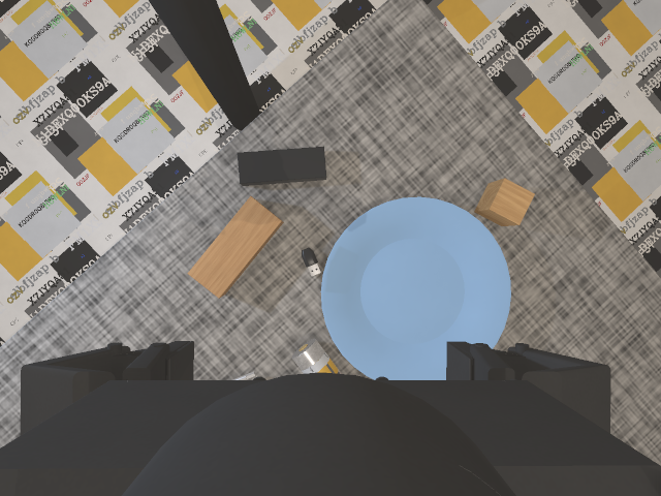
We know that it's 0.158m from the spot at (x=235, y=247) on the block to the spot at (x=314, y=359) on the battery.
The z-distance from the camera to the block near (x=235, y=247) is 0.433m.
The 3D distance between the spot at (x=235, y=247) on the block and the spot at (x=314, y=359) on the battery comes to 0.158m.
